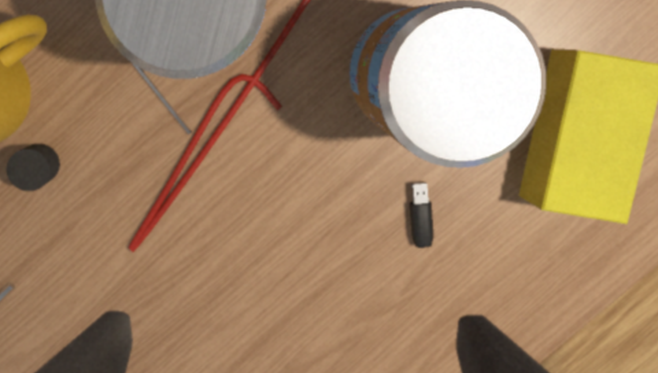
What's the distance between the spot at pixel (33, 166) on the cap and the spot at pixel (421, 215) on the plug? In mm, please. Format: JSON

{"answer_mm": 225}

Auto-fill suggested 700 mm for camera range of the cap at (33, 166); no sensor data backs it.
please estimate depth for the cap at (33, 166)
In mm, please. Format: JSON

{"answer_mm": 397}

